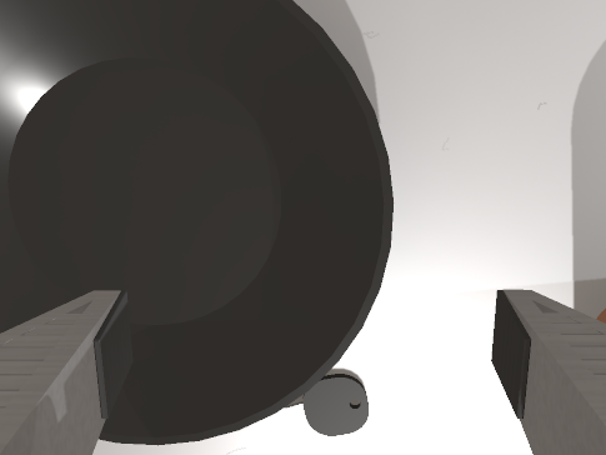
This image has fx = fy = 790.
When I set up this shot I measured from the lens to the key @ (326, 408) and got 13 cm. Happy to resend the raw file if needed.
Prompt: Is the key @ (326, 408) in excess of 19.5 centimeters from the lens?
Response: no

